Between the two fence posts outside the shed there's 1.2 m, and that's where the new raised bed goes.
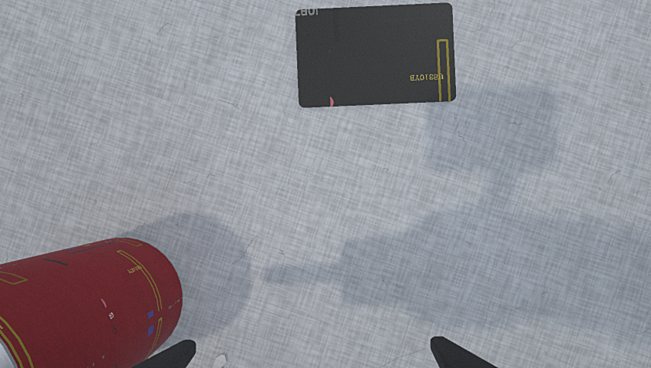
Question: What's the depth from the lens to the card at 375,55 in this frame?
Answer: 0.223 m

